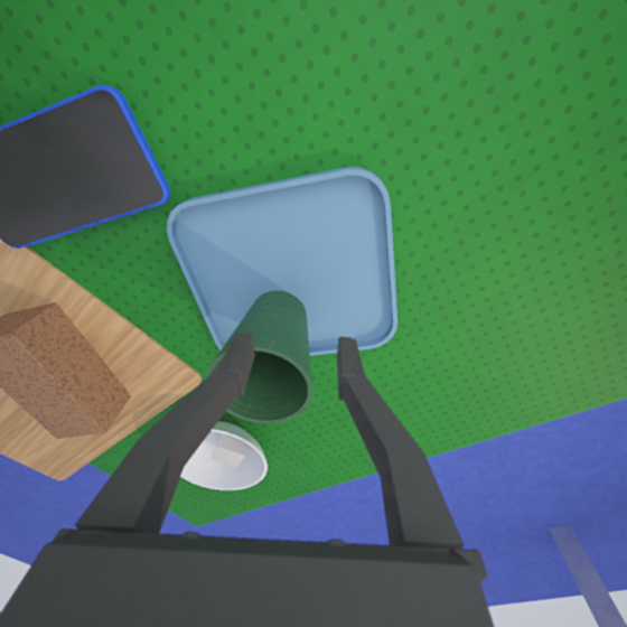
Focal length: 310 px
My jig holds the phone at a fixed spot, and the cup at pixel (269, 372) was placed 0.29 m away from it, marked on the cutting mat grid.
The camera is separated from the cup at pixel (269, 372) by 0.29 m.
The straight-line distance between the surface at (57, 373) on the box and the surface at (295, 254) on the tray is 0.26 m.
